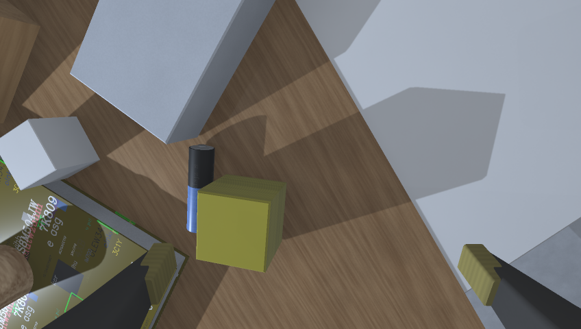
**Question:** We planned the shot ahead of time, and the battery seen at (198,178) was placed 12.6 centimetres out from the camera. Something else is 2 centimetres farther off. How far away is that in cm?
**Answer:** 14.6

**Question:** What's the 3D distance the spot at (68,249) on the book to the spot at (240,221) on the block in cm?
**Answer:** 9.8

